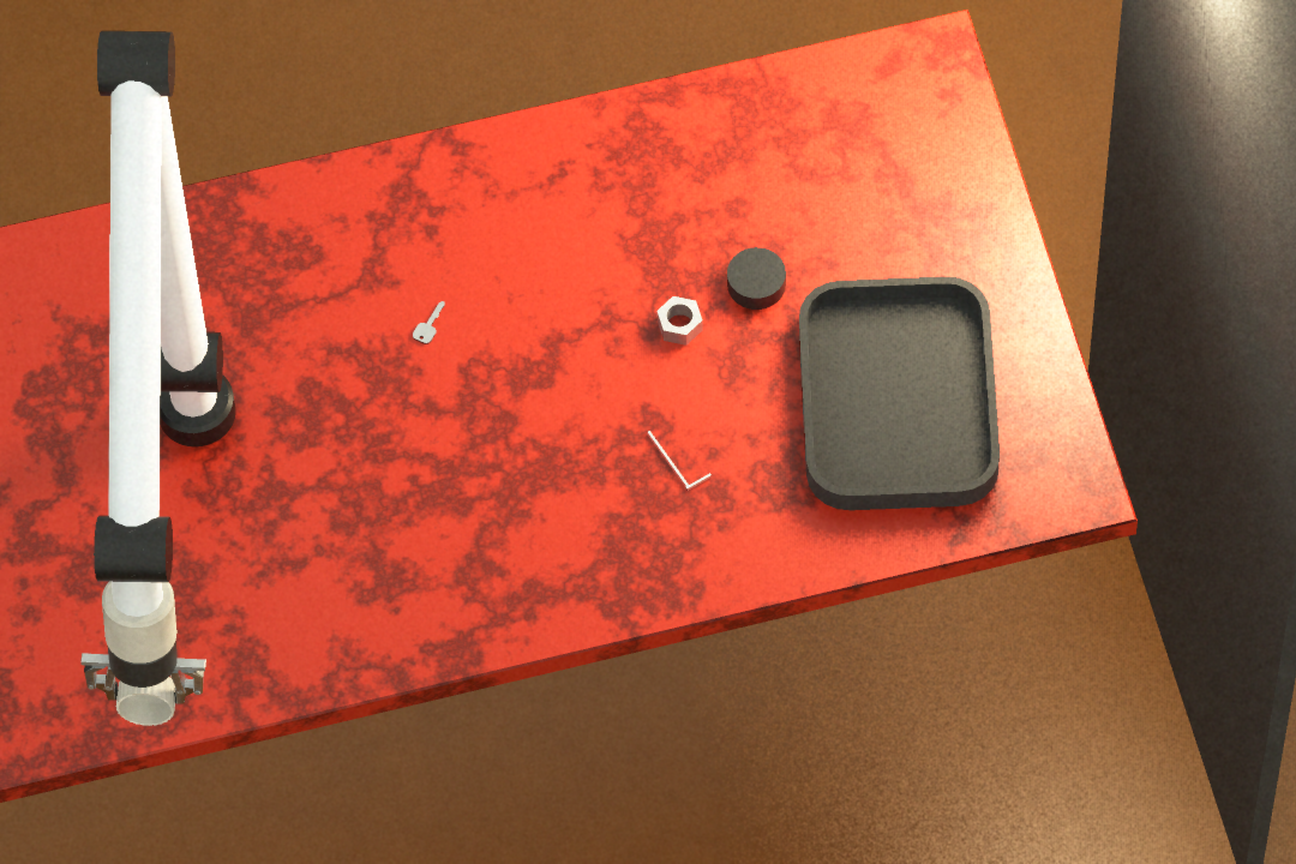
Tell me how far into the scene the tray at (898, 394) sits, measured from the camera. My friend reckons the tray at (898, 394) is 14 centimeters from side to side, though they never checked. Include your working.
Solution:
Physical size ~ 18.2 cm
Endpoints: (803, 398), (995, 388)
Size in the image = sqrt((995 - 803)**2 + (398 - 388)**2) = 192 px
Focal length ~ 5780 px
Depth = focal length * physical size / size in the image = 5780 * 18.2 / 192 = 547.9 cm
